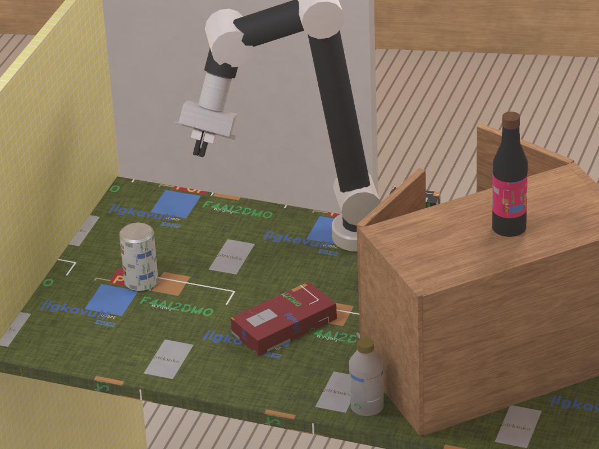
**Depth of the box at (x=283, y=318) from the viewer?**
around 14.2 feet

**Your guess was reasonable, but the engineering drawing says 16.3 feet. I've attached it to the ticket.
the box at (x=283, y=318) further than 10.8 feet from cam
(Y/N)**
Y

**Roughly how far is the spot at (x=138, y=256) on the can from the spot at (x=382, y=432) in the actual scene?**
around 2.4 feet

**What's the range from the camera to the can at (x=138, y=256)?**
around 16.7 feet

